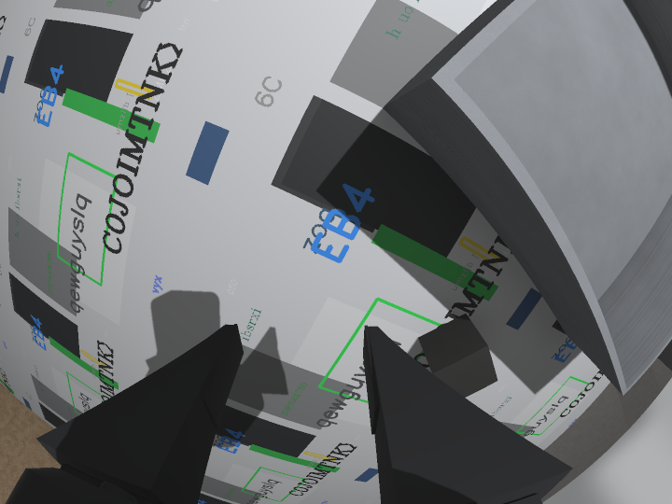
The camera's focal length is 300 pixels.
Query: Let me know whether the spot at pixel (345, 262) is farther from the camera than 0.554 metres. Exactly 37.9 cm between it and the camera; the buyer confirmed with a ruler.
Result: No.
